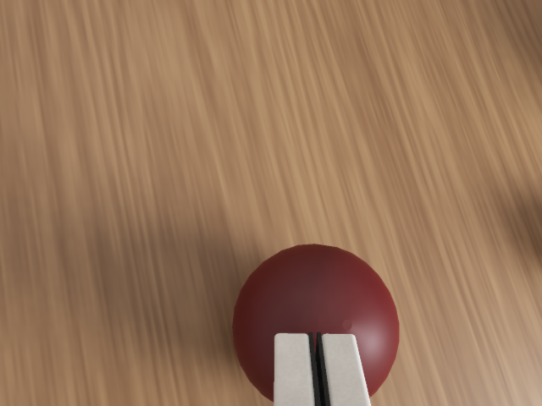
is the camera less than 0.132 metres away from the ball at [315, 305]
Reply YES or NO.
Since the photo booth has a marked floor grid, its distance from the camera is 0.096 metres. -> YES
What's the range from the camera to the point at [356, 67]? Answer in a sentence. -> The range from the camera to the point at [356, 67] is 0.168 metres.
